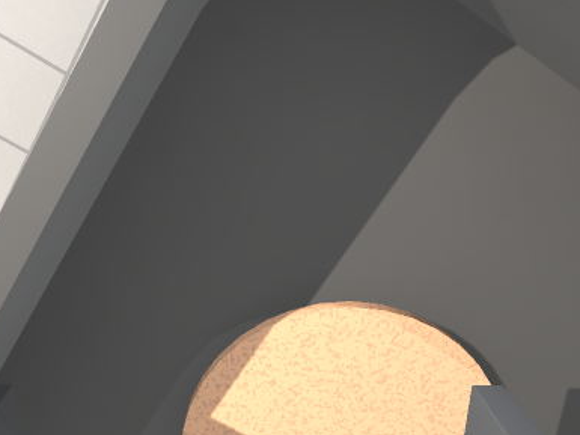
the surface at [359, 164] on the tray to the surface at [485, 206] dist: 3.2 centimetres
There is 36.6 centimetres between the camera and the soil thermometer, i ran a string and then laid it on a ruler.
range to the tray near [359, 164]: 13.4 centimetres
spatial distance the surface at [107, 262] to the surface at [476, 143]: 9.2 centimetres
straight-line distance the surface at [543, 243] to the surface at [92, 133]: 11 centimetres
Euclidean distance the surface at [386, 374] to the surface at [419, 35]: 8.1 centimetres
